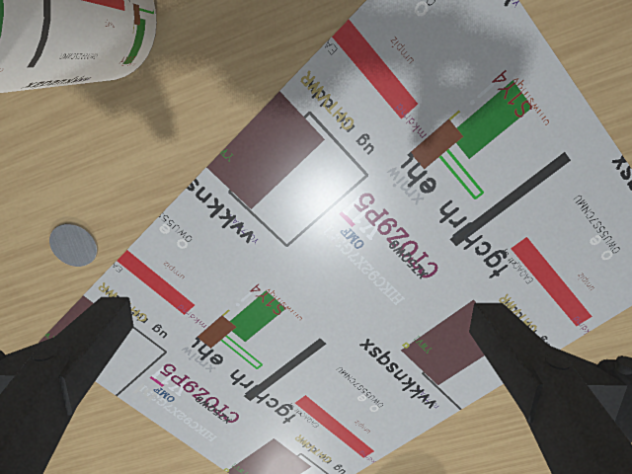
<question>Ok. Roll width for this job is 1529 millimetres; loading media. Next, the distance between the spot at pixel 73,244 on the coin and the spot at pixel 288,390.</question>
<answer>I'd say 148 millimetres.</answer>
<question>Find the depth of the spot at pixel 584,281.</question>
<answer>About 224 millimetres from the camera.</answer>
